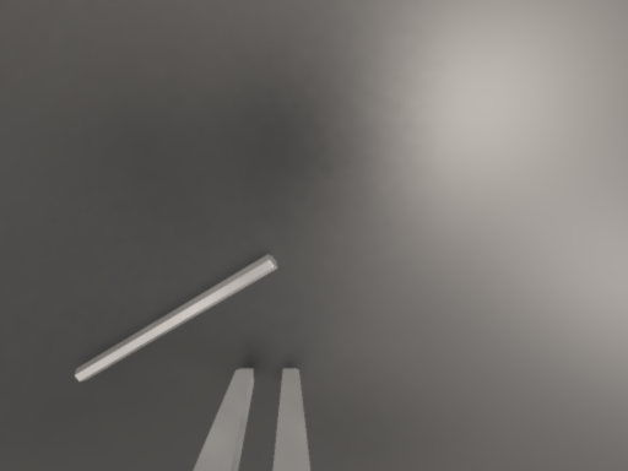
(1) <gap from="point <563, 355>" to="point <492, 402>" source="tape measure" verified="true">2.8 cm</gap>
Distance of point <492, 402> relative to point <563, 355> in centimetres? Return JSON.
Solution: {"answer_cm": 2.8}
